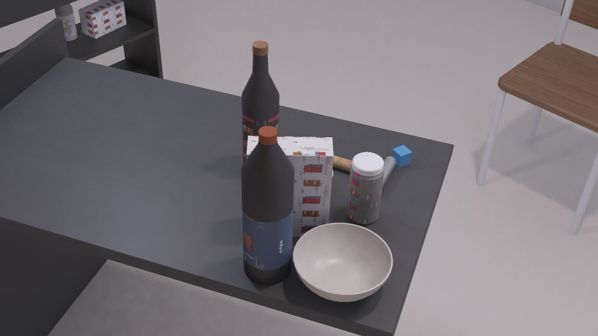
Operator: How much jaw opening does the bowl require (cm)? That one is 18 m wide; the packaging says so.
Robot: About 17.6 cm, going by the photo. Is 18 m a typo?
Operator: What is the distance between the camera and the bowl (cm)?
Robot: ~134.8 cm
